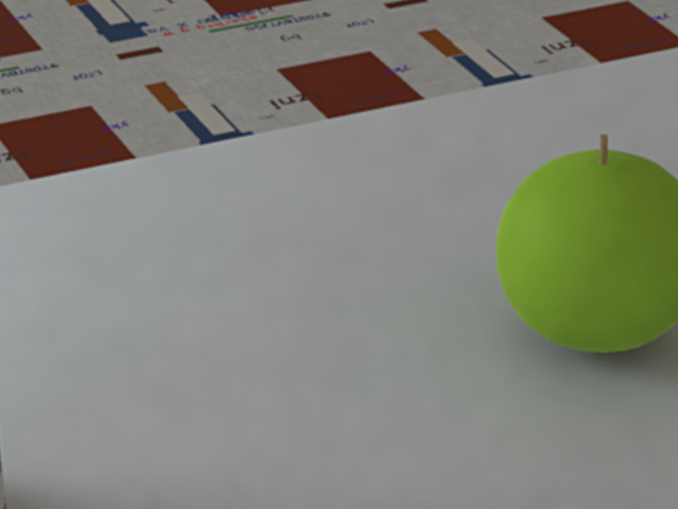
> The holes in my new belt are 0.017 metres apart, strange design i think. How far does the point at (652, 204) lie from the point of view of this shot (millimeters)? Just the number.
851
